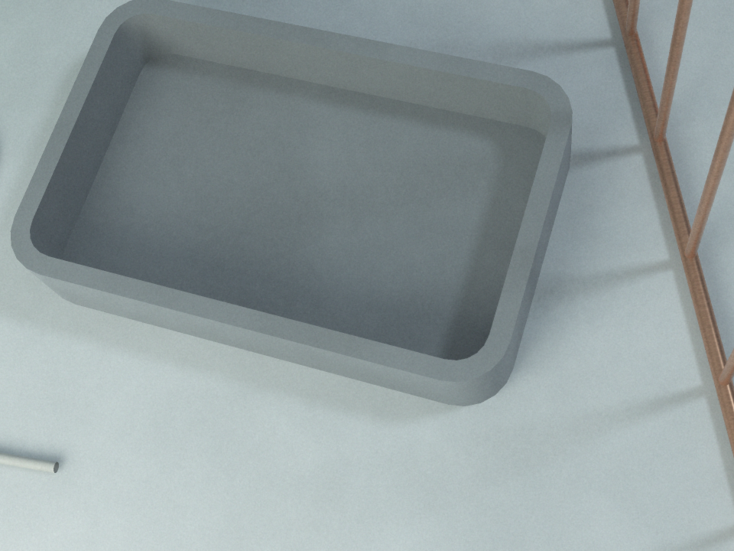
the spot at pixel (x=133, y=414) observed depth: 39.5 cm
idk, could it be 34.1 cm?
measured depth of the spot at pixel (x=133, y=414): 39.5 cm
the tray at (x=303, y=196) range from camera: 41.2 cm
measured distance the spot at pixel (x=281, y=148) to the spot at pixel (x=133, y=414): 11.3 cm
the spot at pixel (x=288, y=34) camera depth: 40.5 cm
